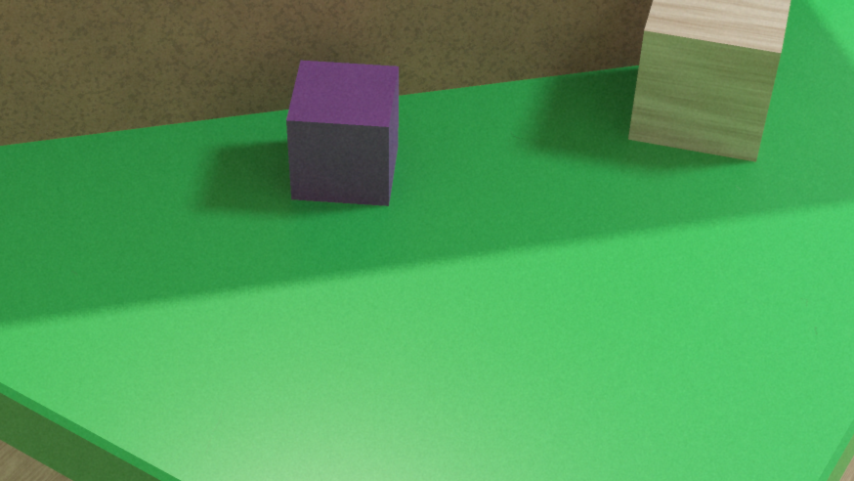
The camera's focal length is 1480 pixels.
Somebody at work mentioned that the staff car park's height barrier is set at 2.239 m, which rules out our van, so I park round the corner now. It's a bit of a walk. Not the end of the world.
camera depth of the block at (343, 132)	0.477 m
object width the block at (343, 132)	0.038 m
